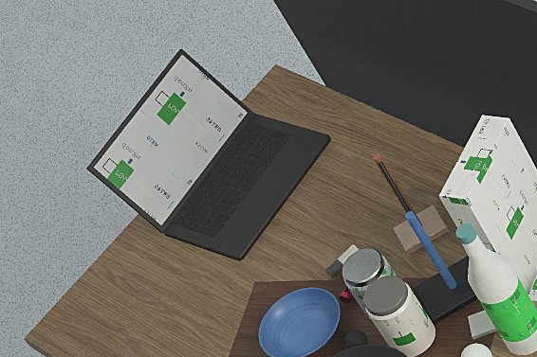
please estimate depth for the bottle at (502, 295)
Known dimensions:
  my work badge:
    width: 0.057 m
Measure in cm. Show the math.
True span: about 7.6 cm
Opposite edges: (478, 299), (518, 276)
Apparent span = sqrt((518 - 478)^2 + (299 - 276)^2) = 46 px
Focal length: about 2360 px
Depth = focal length * true span / apparent span = 2360 * 7.6 / 46 = 389.9 cm
